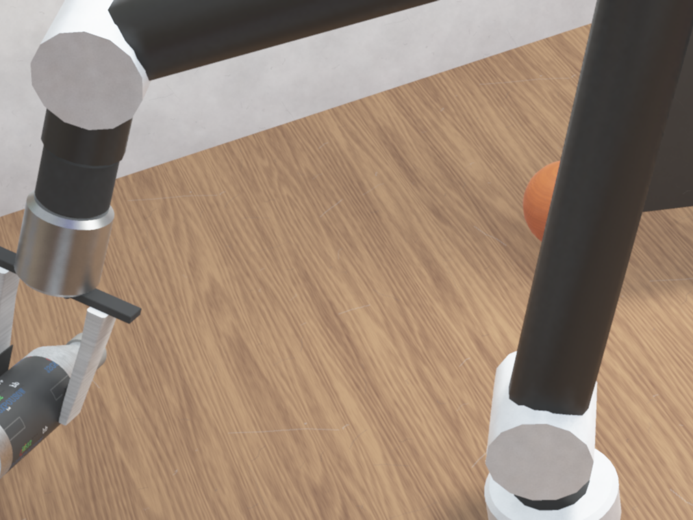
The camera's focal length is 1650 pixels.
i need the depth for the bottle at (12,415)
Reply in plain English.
It's about 112.6cm away.
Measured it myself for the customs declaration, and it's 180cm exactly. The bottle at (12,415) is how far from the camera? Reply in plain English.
You said it's 180cm.
